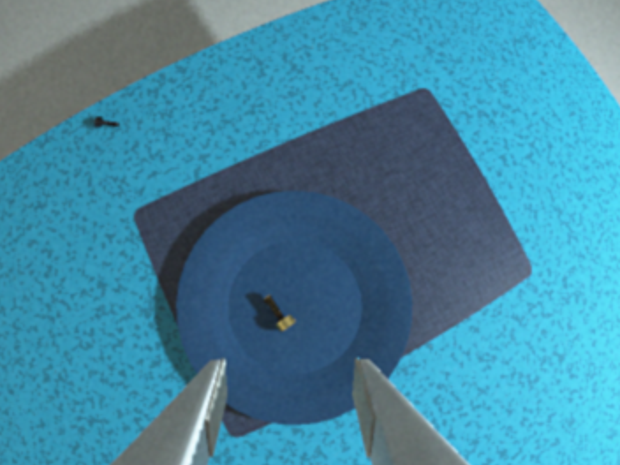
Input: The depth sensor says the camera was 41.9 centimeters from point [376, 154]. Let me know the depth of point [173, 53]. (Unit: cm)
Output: 123.5 centimeters
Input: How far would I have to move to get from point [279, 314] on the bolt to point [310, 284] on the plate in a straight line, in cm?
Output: 4.2 centimeters
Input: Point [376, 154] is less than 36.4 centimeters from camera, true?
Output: nope
